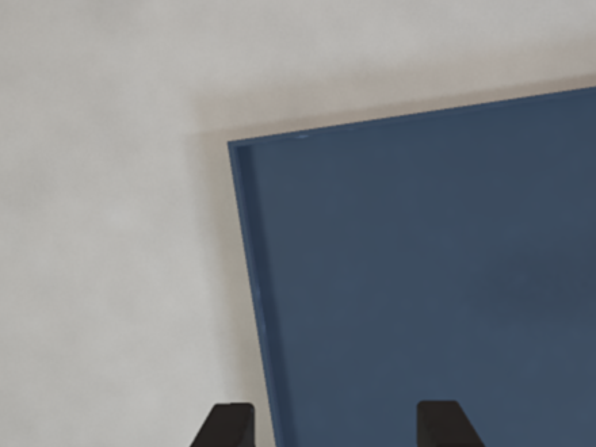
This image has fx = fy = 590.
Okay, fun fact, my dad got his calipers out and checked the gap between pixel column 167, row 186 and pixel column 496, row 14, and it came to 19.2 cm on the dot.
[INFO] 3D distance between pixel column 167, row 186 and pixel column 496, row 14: 19.2 cm
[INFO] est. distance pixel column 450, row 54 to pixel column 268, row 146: 10.5 cm
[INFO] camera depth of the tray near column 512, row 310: 30.2 cm
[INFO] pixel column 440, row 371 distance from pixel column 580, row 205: 11.3 cm
